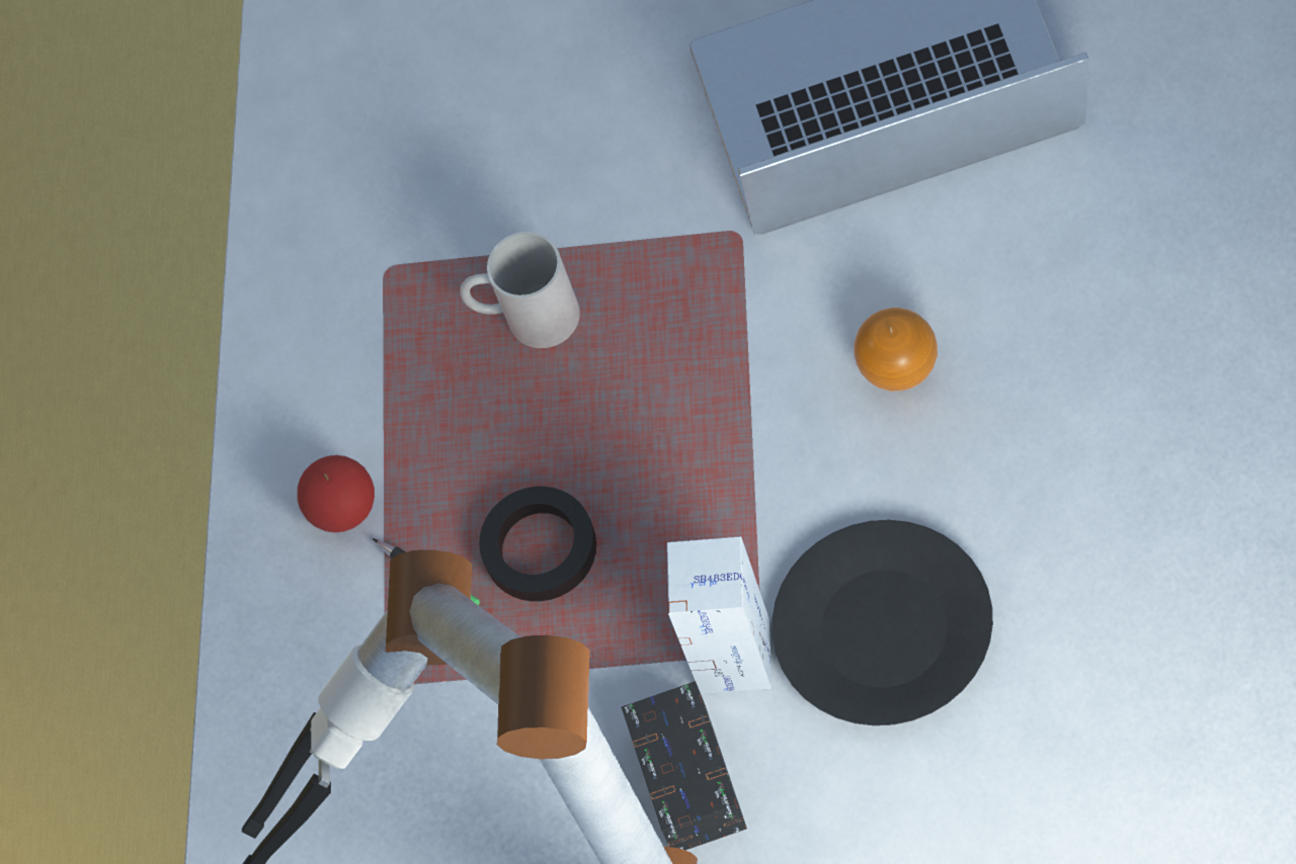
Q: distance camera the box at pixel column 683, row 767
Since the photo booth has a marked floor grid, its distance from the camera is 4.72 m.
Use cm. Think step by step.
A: Distance ≈ 472.0 cm (given)
There's nothing to calculate: the depth is 472.0 cm.
